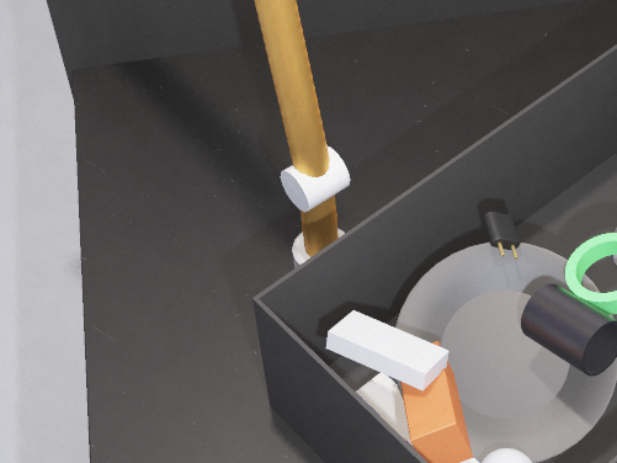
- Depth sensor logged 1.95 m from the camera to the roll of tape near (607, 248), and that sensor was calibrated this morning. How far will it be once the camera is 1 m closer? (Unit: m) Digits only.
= 0.95
